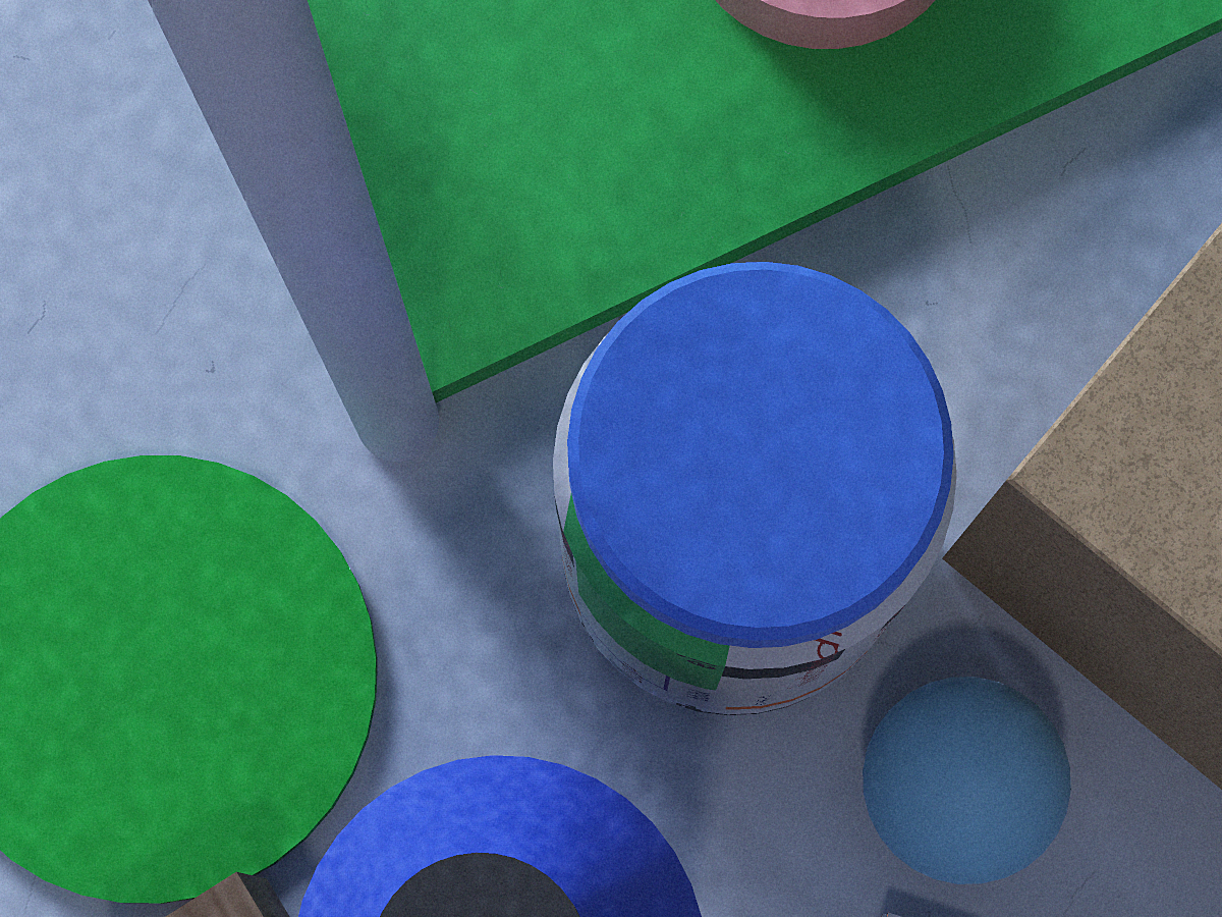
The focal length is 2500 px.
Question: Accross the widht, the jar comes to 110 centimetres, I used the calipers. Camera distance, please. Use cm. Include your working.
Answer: 110 centimetres can't be right, so I'll go by the picture.
Actual span ≈ 7.3 cm
Opposite edges: (590, 355), (899, 611)
Apparent span = √((899 - 590)² + (611 - 355)²) = 401 px
Depth = focal length · actual span / apparent span = 2500 · 7.3 / 401 = 45.5 cm
